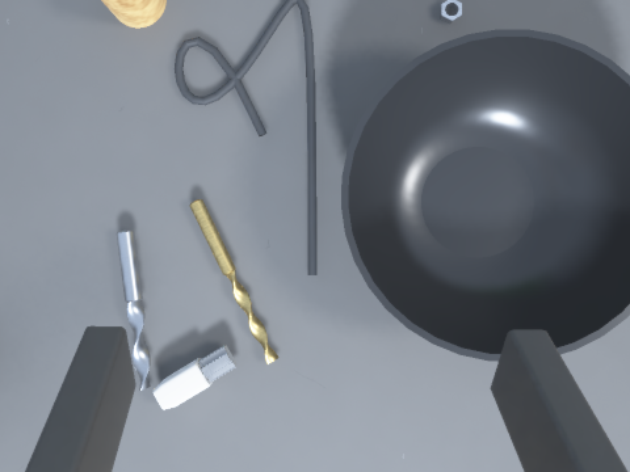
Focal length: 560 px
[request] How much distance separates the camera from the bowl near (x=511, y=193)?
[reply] Roughly 11 inches.
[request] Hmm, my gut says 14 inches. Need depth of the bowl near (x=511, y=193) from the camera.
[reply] Roughly 11 inches from the viewpoint.
